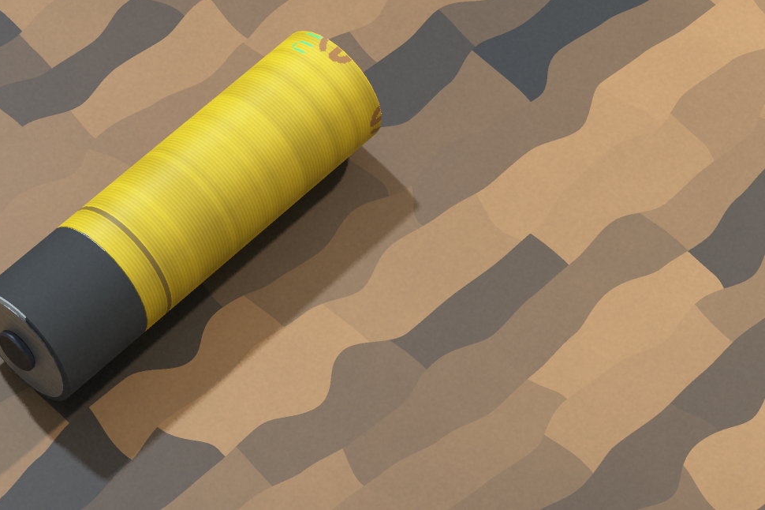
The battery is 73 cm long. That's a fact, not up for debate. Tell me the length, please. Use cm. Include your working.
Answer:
73 cm can't be right, so I'll go by the picture.
Distance from the camera ≈ 47.1 cm
Endpoints: (4, 361), (358, 65)
Span in the image = √((358 − 4)² + (361 − 65)²) = 461 px
Focal length ≈ 3030 px
Physical span = distance from the camera × span in the image / focal length = 47.1 × 461 / 3030 = 7.2 cm
